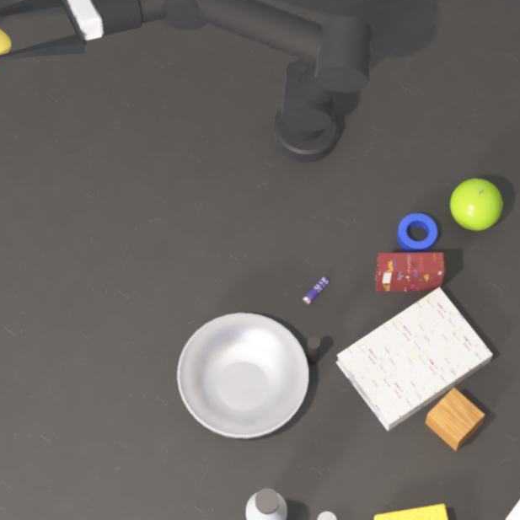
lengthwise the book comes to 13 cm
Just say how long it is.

It's 13 cm long.

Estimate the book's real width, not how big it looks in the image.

9 cm

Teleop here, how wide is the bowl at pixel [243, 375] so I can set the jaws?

13 cm wide.

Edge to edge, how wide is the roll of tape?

4 cm wide.

